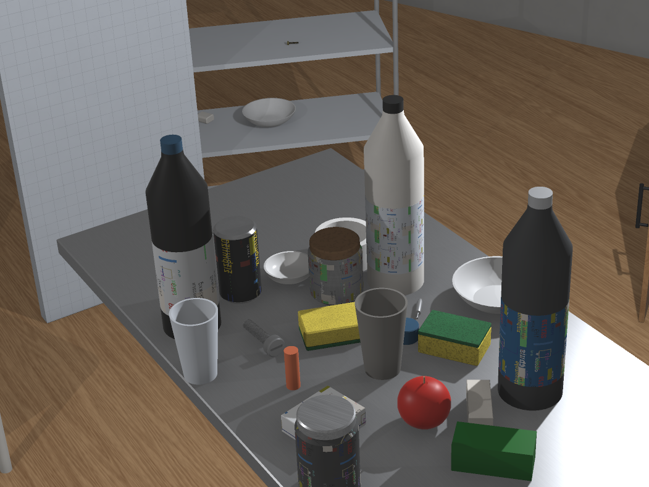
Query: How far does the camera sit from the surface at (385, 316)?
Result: 1.75 metres.
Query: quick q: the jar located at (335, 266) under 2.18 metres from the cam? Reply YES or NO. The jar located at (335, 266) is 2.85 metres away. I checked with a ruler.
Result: NO.
